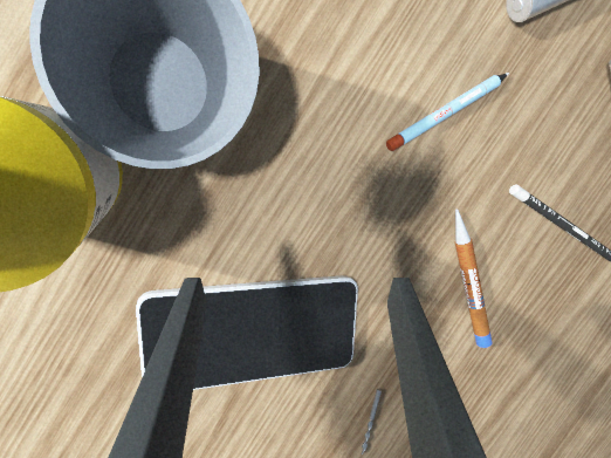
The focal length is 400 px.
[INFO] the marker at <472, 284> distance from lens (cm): 30
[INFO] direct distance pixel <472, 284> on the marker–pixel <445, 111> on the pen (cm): 13
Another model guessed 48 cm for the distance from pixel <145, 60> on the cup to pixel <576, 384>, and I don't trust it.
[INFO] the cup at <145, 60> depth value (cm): 21
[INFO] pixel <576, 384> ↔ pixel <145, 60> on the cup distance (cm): 45
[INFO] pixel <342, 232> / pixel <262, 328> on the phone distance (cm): 8
